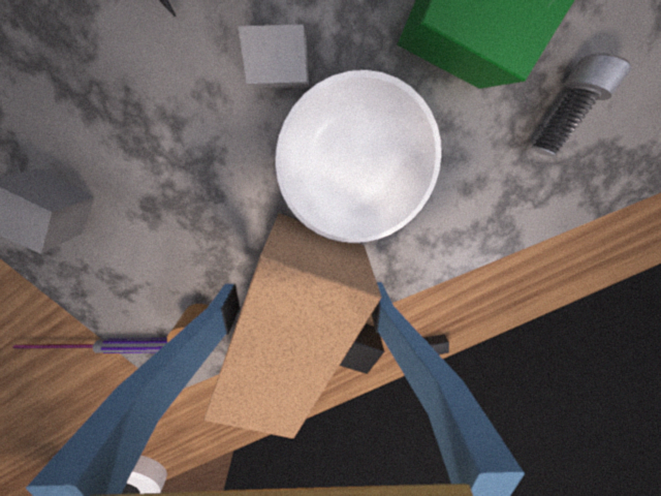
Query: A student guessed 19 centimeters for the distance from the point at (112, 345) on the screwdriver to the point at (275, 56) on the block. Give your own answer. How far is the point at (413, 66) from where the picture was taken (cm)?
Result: 15.7
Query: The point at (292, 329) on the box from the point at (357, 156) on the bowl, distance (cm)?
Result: 11.7
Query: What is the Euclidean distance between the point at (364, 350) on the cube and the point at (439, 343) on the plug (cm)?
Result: 7.8
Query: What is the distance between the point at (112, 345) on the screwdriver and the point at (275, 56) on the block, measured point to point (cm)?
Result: 26.7
